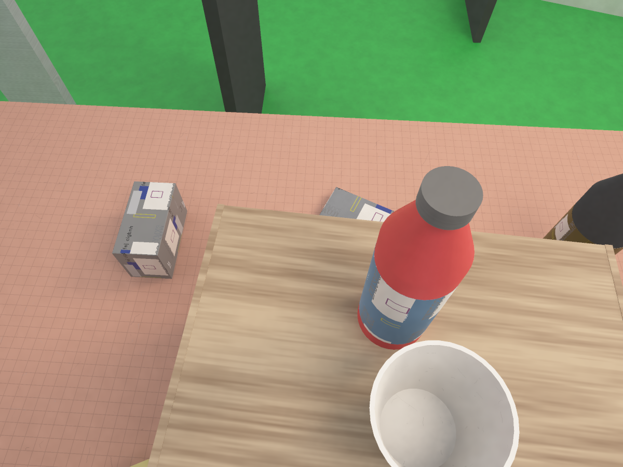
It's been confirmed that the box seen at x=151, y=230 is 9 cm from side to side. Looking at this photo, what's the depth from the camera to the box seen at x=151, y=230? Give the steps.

True size ≈ 9.0 cm (as stated)
Edges: (121, 222), (181, 236)
Size in the image = √((181 - 121)² + (236 - 222)²) = 62 px
Focal length ≈ 450 px
Distance = focal length × true size / size in the image = 450 × 9.0 / 62 = 65.3 cm
